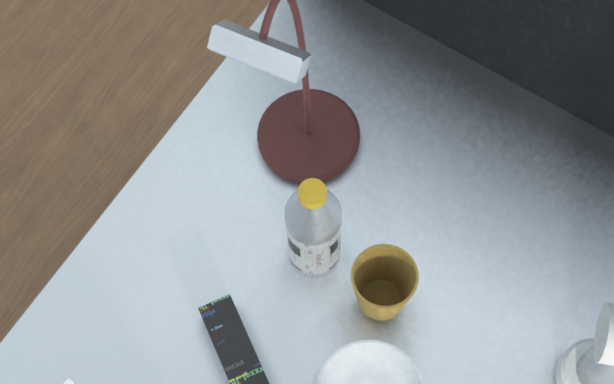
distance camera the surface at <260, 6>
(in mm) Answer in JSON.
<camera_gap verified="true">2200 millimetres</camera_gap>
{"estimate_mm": 2200}
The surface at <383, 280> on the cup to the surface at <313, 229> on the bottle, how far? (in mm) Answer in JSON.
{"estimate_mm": 175}
